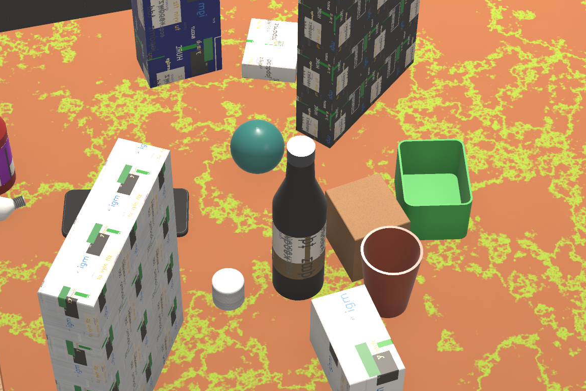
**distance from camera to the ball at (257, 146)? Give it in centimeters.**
Maybe 175 centimeters.

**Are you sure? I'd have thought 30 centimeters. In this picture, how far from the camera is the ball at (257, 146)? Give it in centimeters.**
Close to 175 centimeters.

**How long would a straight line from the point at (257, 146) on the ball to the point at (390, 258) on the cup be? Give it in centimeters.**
About 22 centimeters apart.

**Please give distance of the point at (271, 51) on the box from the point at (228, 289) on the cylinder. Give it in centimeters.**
Estimated: 39 centimeters.

